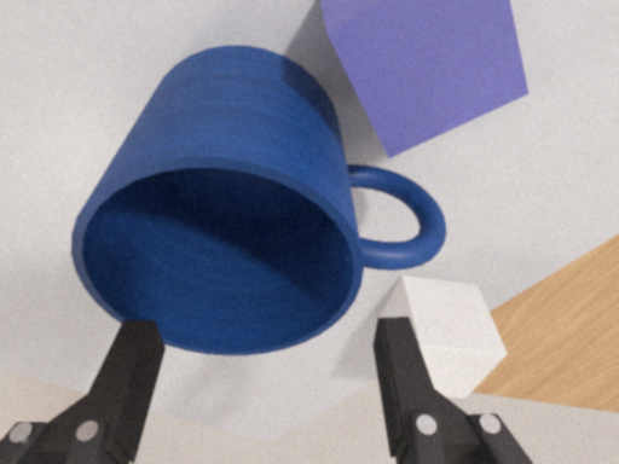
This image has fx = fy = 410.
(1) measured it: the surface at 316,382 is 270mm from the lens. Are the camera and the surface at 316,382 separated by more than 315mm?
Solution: nope
